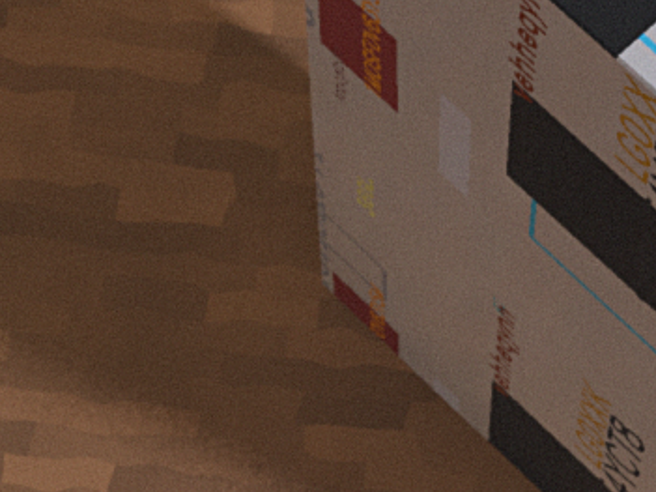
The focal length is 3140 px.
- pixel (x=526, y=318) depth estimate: 86.6 centimetres.
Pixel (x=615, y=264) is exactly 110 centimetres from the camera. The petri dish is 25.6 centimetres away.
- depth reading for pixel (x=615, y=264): 110 centimetres.
